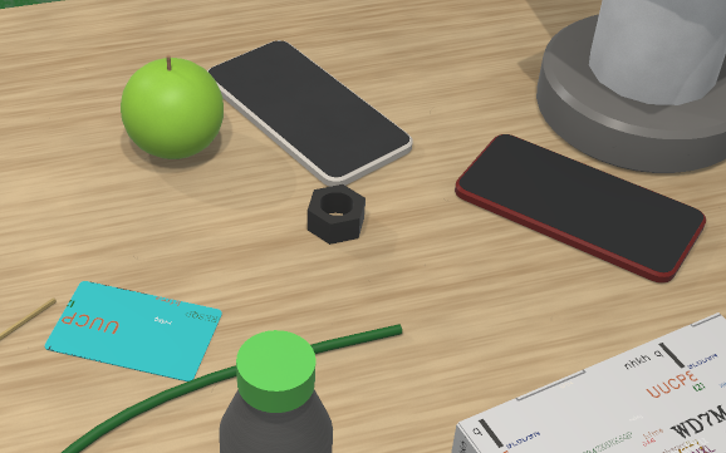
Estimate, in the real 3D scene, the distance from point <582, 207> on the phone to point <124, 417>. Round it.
12 inches
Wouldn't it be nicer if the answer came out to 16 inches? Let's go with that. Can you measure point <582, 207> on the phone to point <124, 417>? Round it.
12 inches
